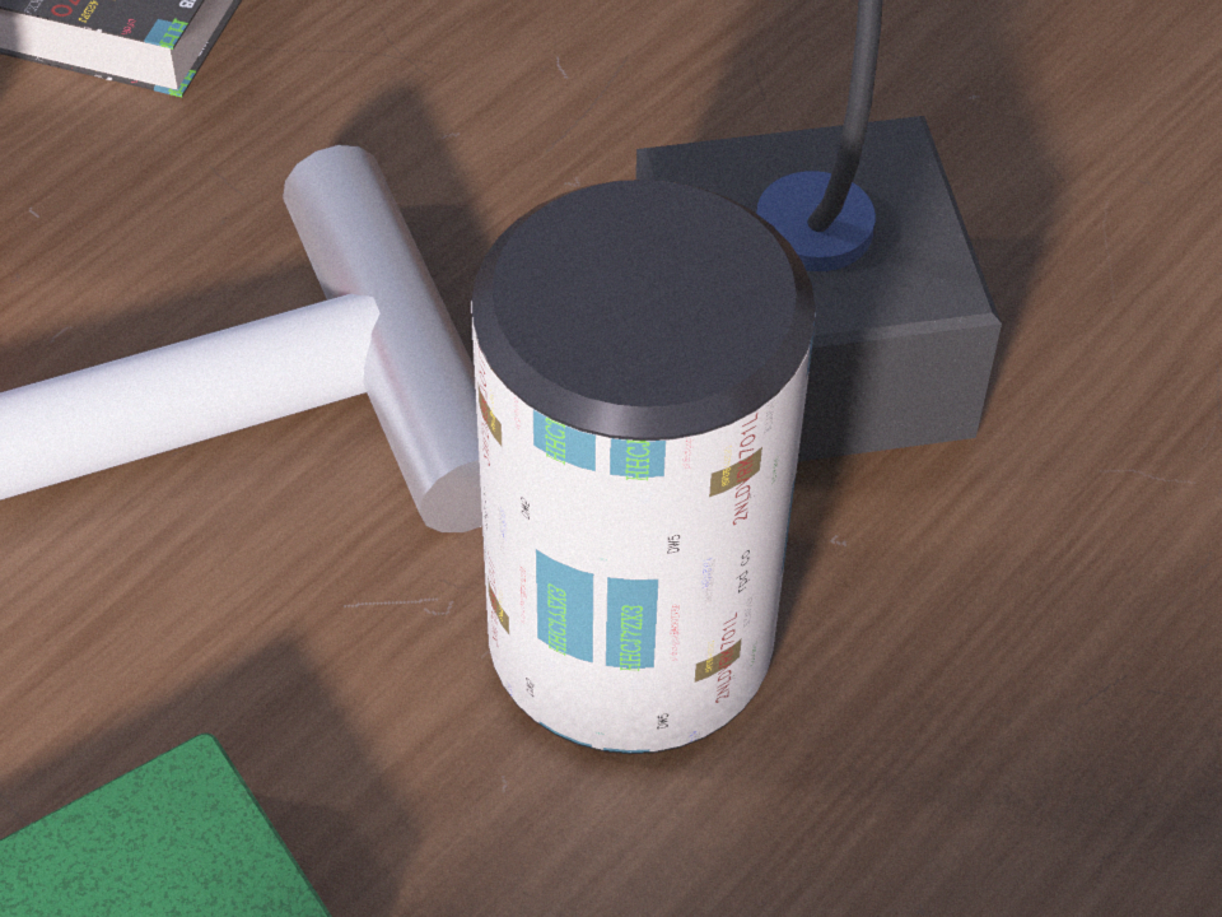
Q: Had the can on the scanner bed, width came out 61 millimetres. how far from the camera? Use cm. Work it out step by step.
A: Real size = 6.1 cm (as stated)
Edge pixels: (480, 473), (797, 459)
Size in pixels = √((797 − 480)² + (473 − 459)²) = 317 px
Focal length ≈ 2290 px
Depth = focal length × real size ÷ size in pixels = 2290 × 6.1 ÷ 317 = 44.1 cm
